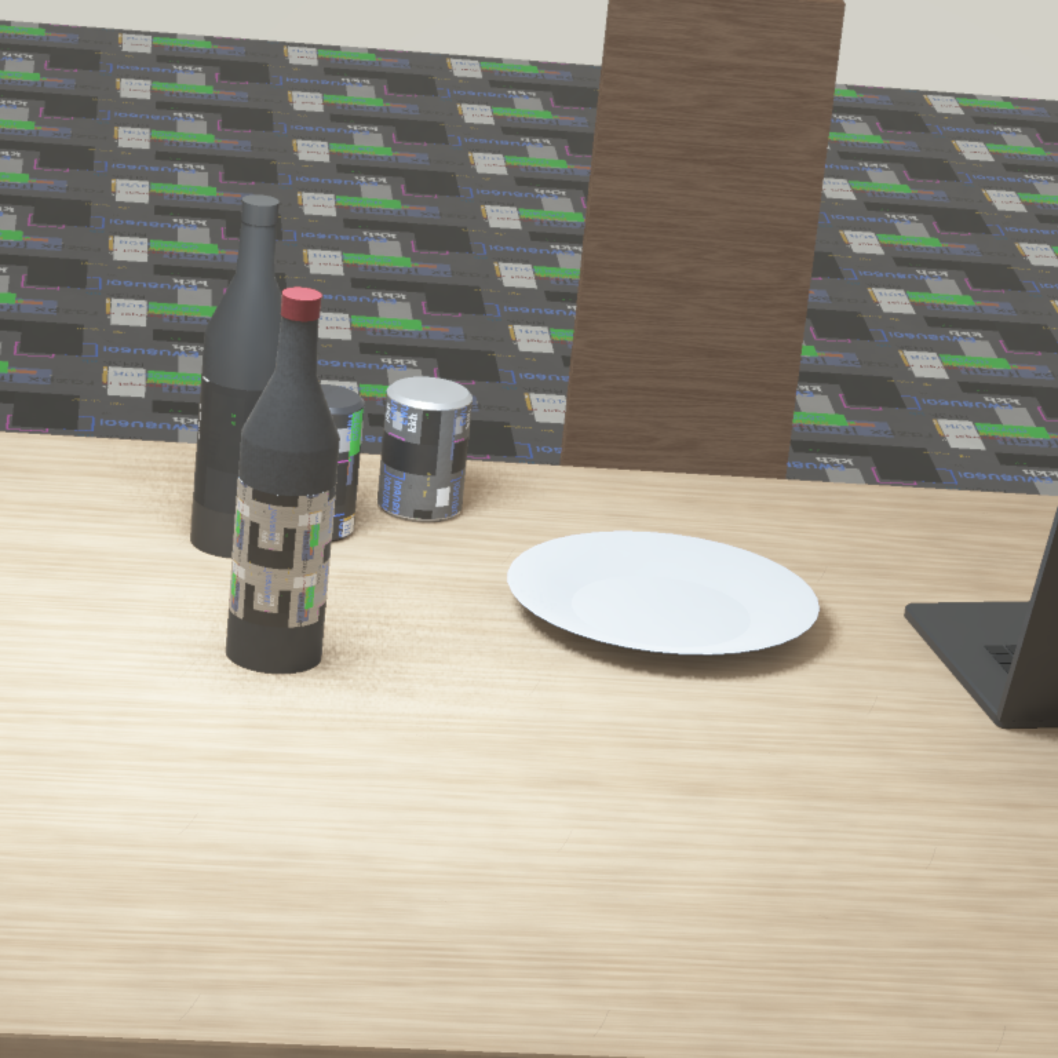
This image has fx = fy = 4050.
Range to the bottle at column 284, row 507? Estimated at 3.11 m.
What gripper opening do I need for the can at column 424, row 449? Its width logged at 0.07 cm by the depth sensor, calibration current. Roughly 0.07 m. The 0.07 cm figure must have the wrong number or unit.
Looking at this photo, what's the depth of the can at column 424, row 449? Maybe 3.47 m.
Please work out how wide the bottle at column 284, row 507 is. Probably around 0.07 m.
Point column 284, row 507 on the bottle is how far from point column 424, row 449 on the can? About 0.37 m apart.
